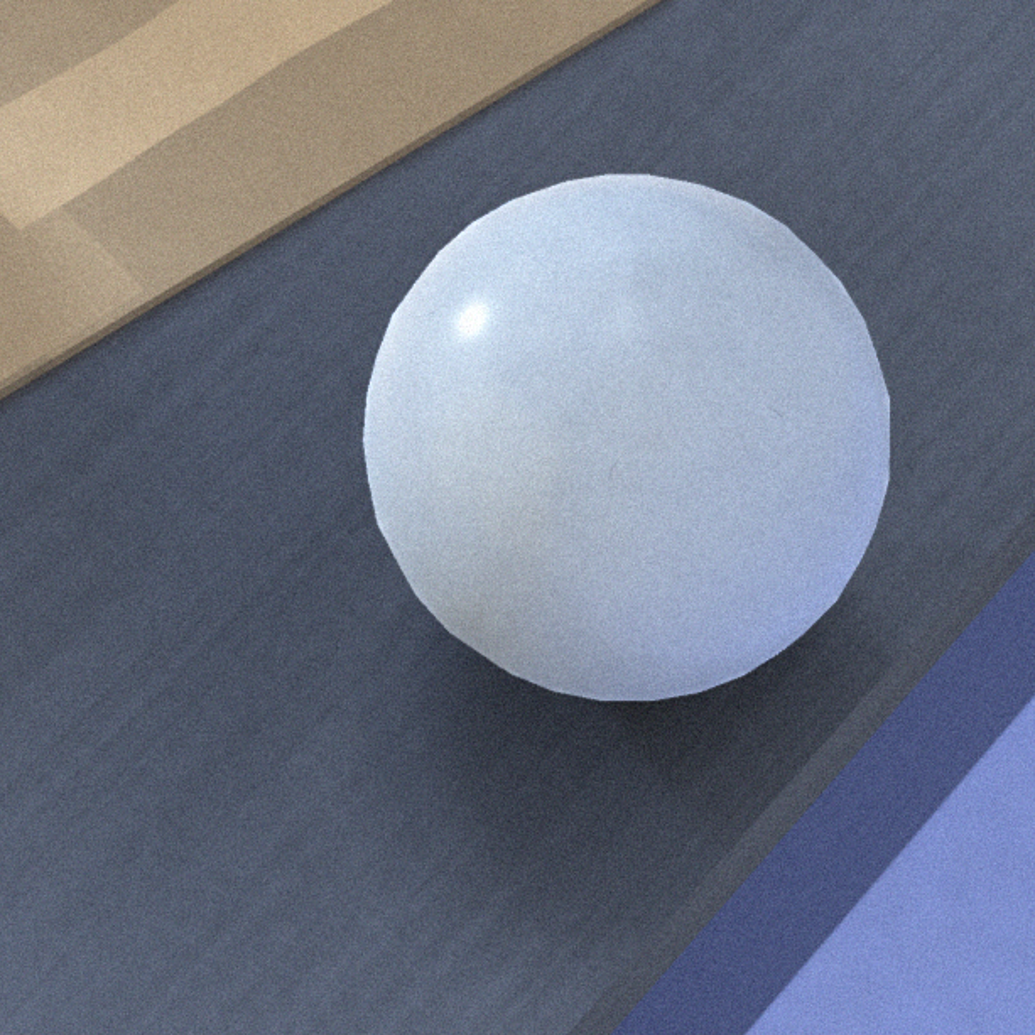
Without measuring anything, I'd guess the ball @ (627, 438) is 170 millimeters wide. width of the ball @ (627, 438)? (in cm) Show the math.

Depth ≈ 33.9 cm
Edges: (363, 437), (888, 437)
Apparent size = 888 - 363 = 525 px
Focal length ≈ 4250 px
True size = depth × apparent size / focal length = 33.9 × 525 / 4250 = 4.2 cm
